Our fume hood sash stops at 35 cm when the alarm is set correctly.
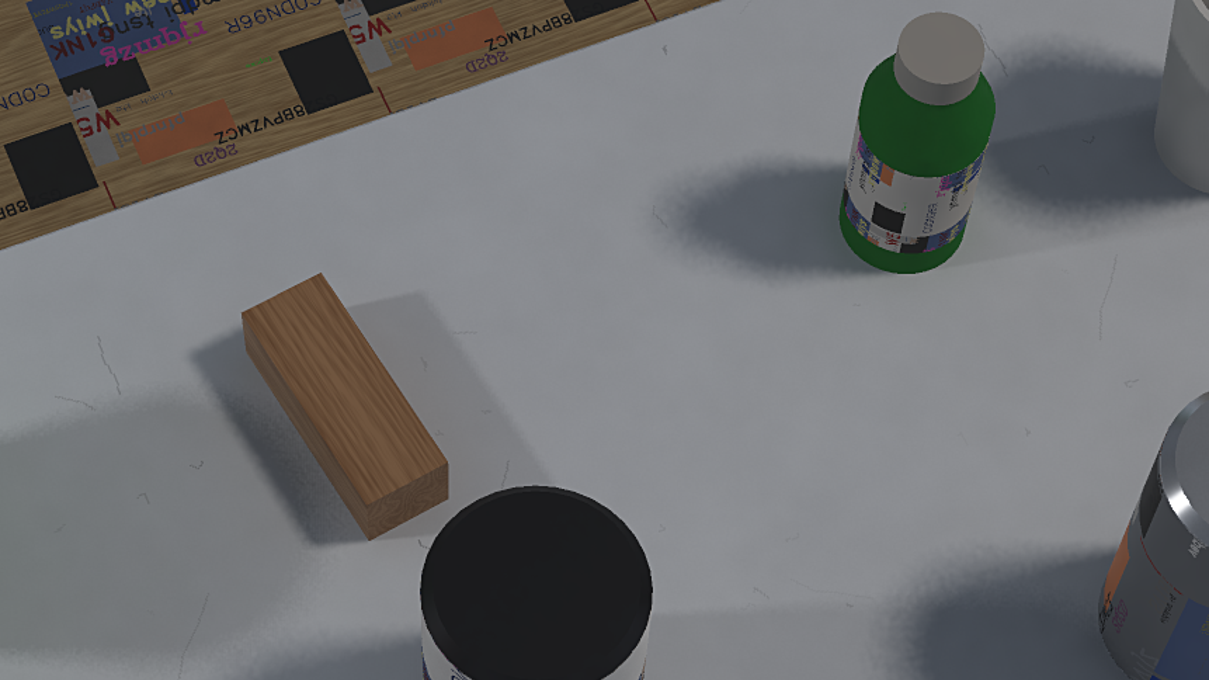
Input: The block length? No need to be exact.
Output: Roughly 9 cm at its longest.
